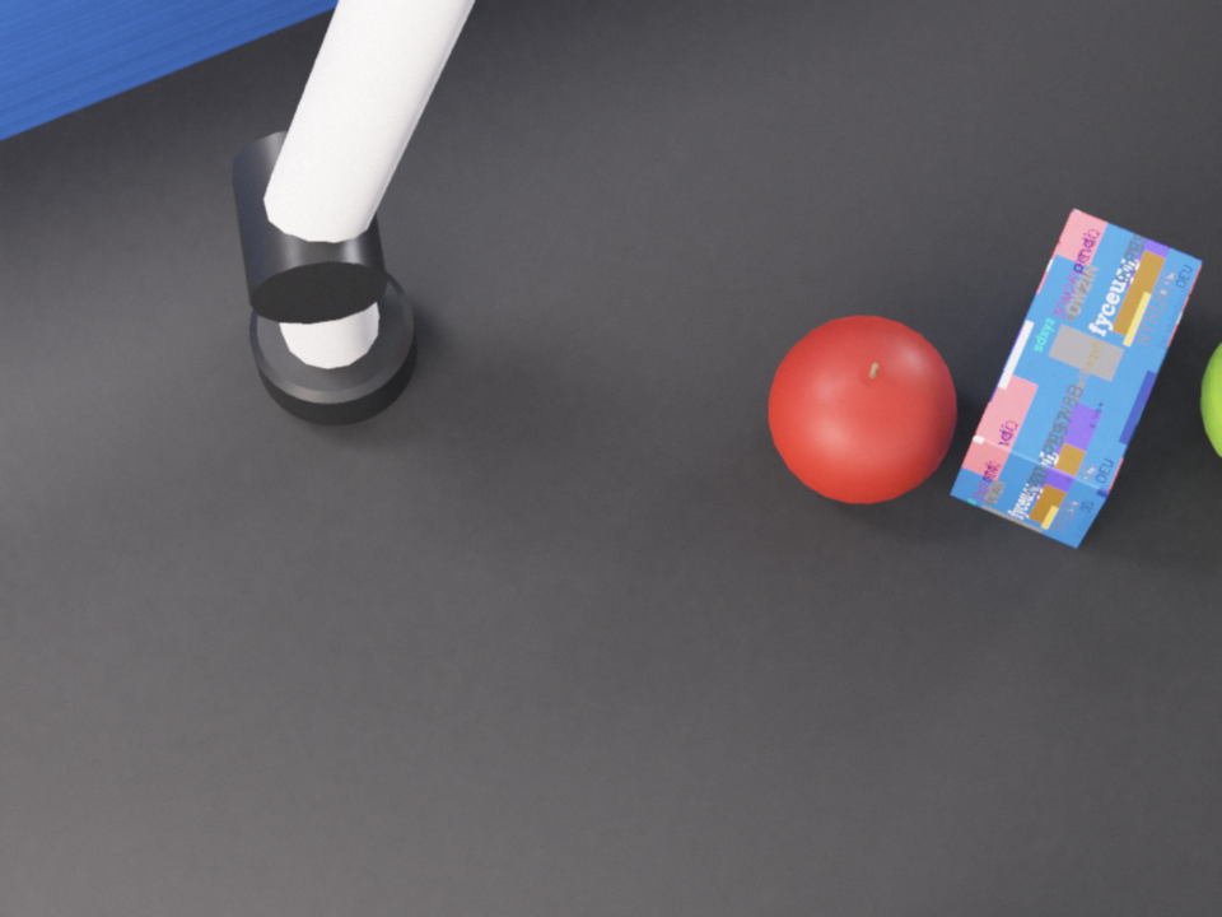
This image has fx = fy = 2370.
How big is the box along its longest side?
14 cm

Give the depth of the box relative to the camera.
104 cm

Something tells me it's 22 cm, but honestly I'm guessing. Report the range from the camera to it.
104 cm

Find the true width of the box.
6 cm

